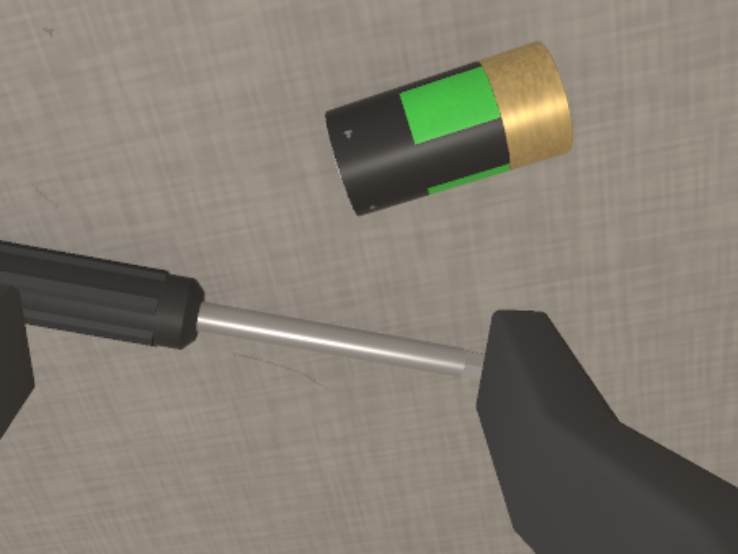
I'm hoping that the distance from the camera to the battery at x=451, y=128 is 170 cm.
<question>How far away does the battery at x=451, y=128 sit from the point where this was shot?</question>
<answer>14 cm</answer>
